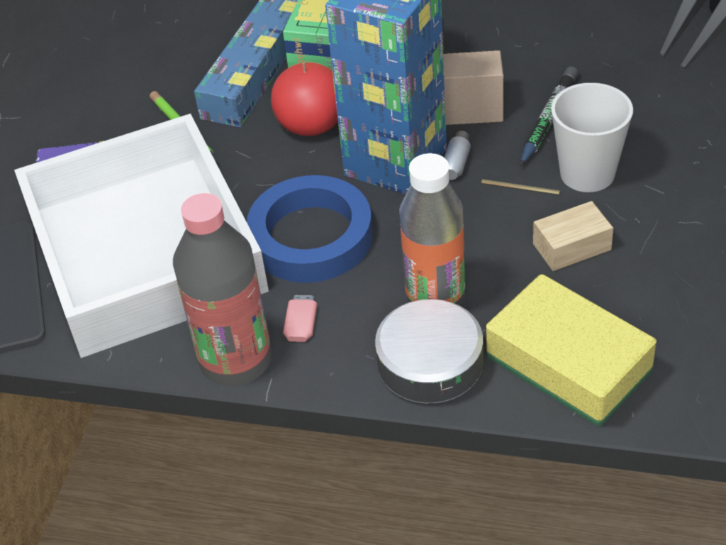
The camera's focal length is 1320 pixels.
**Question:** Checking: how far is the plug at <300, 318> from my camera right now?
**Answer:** About 109.8 centimetres

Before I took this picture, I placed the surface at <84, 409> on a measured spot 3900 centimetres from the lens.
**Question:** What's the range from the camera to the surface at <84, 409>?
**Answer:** Roughly 200.2 centimetres. The 3900 centimetres figure must have the wrong number or unit.

